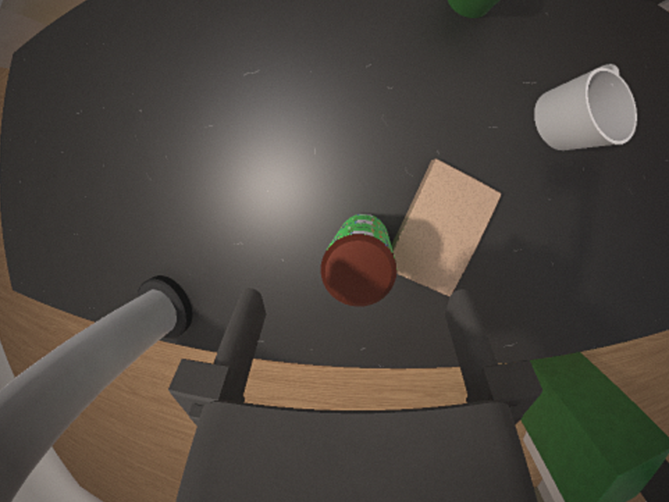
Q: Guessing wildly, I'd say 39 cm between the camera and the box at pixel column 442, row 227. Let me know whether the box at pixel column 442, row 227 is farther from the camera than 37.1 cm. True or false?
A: False.
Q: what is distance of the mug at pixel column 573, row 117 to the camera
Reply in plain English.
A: It's about 20.7 cm away.
